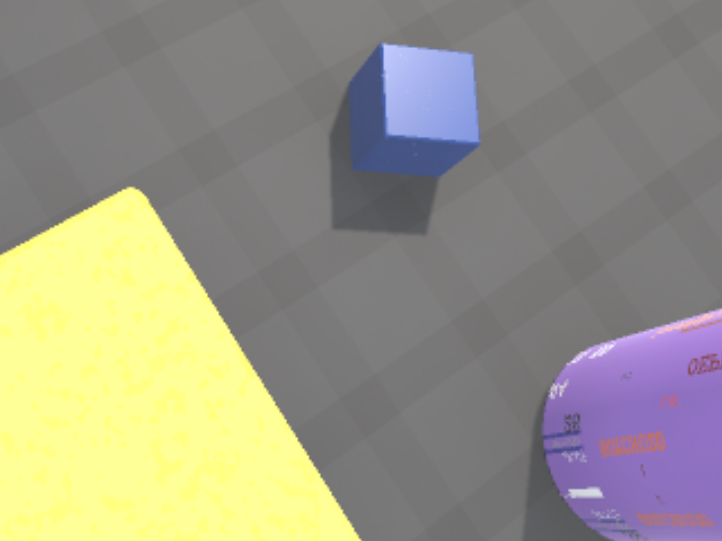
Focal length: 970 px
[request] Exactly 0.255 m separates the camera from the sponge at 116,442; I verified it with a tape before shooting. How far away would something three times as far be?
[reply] 0.765 m.
